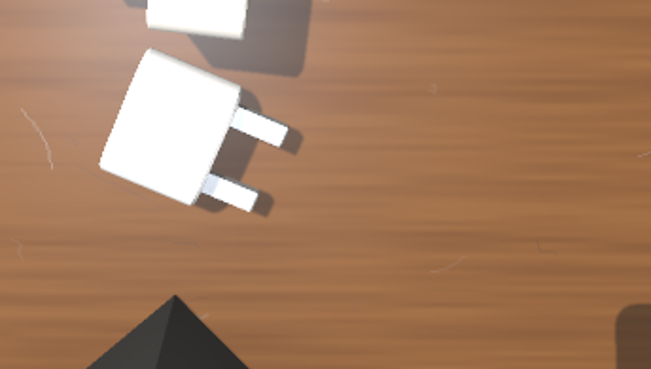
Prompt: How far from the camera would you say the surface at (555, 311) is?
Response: 0.352 metres

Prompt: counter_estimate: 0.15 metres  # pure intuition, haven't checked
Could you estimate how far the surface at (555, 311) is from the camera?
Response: 0.352 metres

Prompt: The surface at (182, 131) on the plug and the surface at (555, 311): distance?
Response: 0.134 metres

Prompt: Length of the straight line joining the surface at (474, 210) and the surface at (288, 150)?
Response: 0.061 metres

